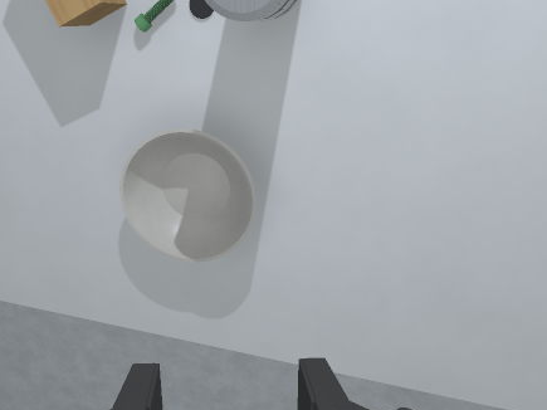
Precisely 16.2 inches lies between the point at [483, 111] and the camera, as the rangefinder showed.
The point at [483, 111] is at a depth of 16.2 inches.
